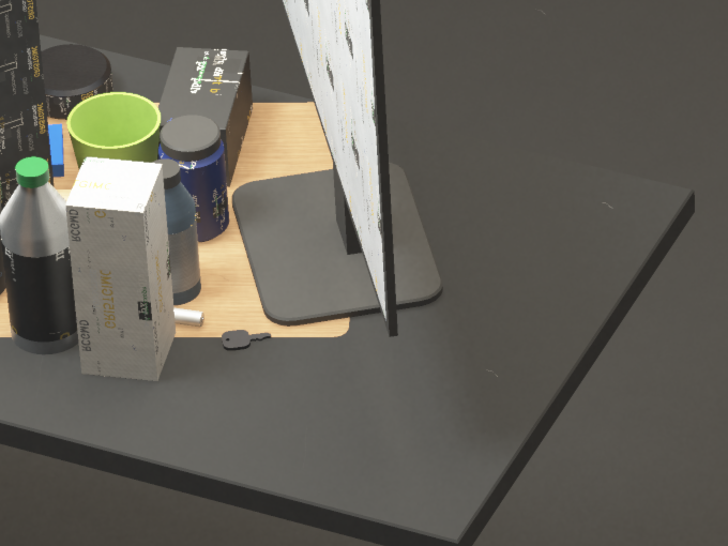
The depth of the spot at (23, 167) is 5.5 metres.
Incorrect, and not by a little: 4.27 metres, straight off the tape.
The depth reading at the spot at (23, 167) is 4.27 metres.
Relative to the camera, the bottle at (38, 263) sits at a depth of 4.29 metres.
